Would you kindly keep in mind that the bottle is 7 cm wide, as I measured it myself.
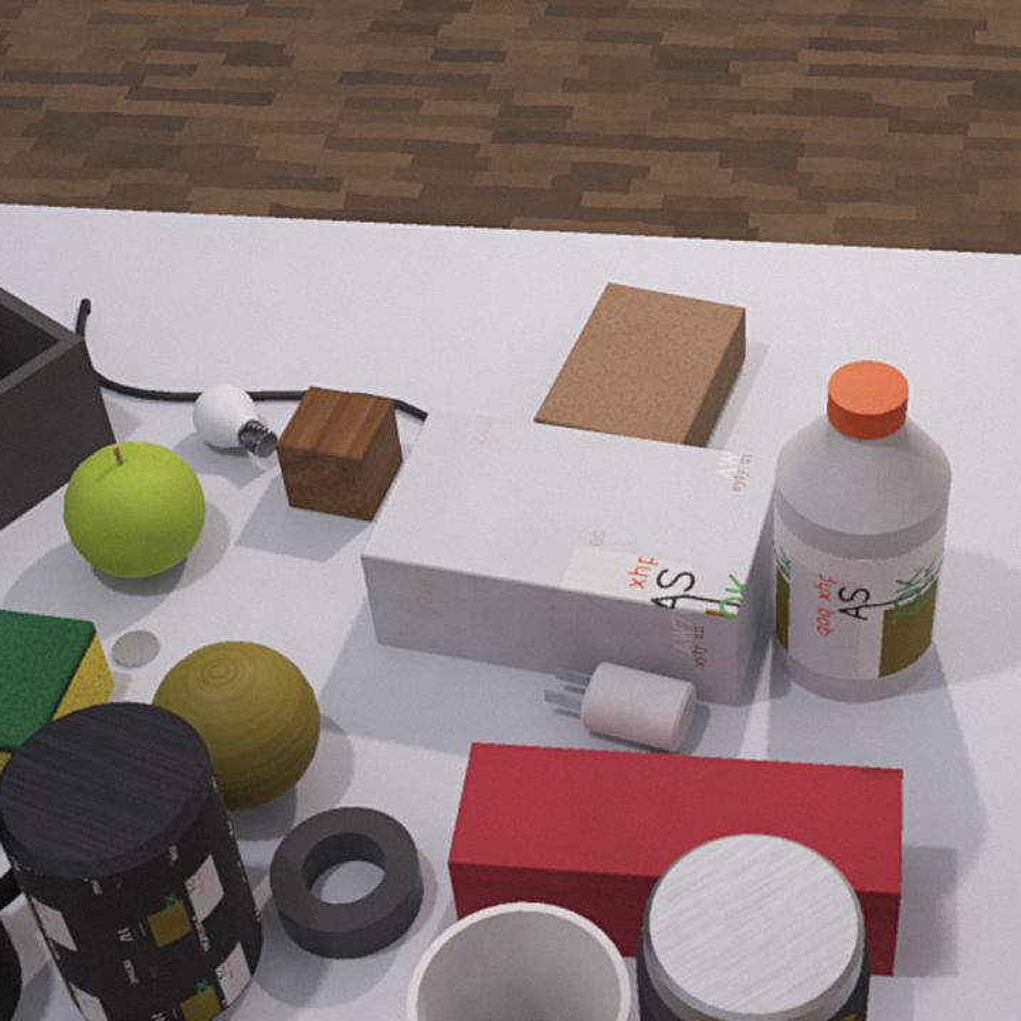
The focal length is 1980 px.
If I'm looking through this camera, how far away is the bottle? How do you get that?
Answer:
Physical span = 7.0 cm (from the question)
Opposite edges: (775, 527), (945, 536)
Span in pixels = √((945 - 775)² + (536 - 527)²) = 170 px
Distance from the camera = focal length × physical span / span in pixels = 1980 × 7.0 / 170 = 81.5 cm
